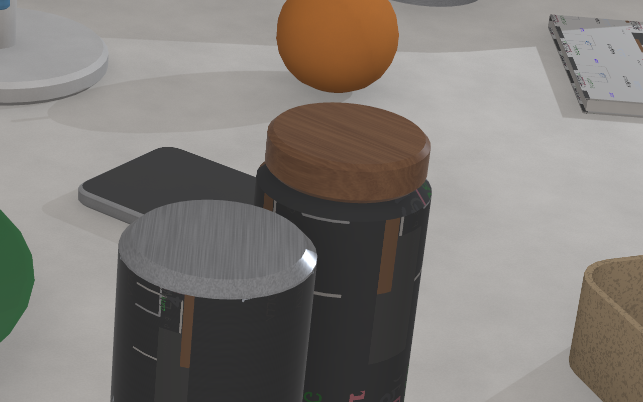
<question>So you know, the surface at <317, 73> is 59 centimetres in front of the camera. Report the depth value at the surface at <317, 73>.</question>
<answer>59 centimetres</answer>
